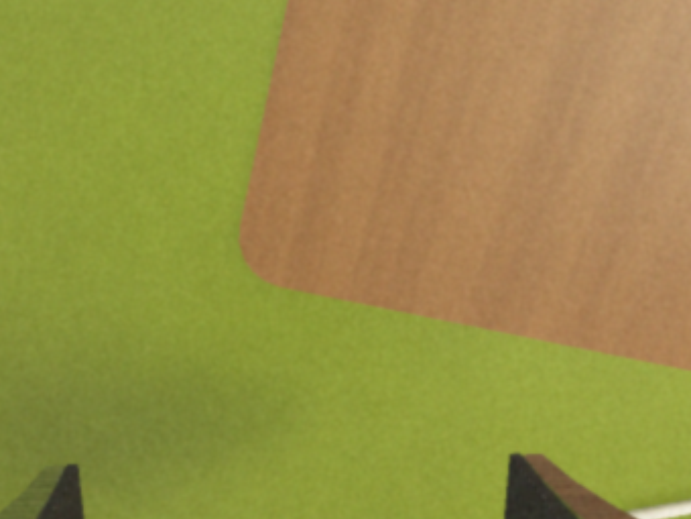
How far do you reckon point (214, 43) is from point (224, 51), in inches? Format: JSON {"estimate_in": 0.1}
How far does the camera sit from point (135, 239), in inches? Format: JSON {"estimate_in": 5.3}
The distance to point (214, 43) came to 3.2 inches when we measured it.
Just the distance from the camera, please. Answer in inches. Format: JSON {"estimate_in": 3.2}
